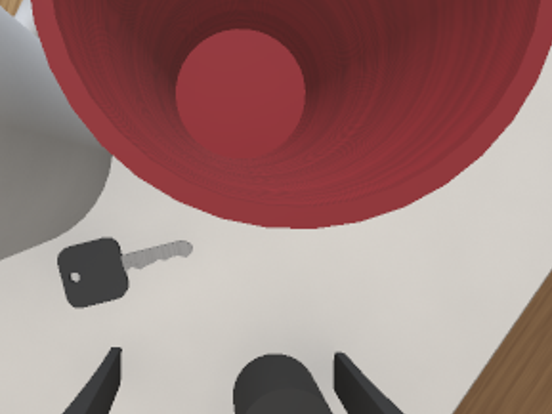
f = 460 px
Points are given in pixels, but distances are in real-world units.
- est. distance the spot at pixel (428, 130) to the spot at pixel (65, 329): 6 inches.
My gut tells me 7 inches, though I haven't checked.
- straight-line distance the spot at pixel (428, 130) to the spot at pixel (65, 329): 6 inches.
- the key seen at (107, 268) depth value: 6 inches.
